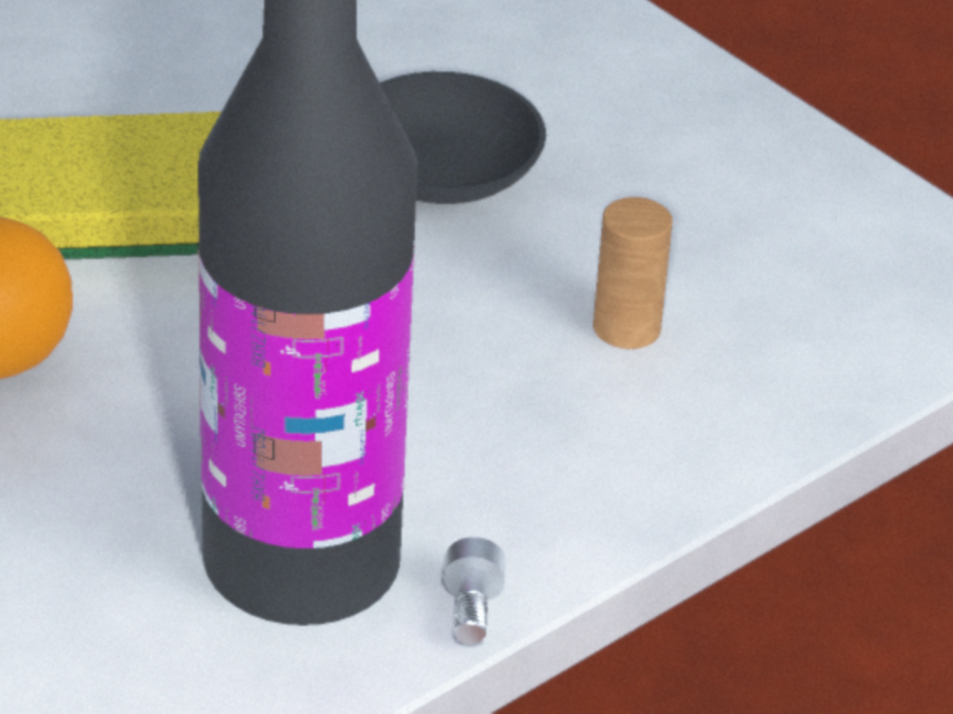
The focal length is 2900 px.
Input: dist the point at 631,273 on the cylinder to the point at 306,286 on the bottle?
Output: My estimate is 24.1 cm.
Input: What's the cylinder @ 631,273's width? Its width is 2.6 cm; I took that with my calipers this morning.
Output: 2.6 cm, as you mentioned.
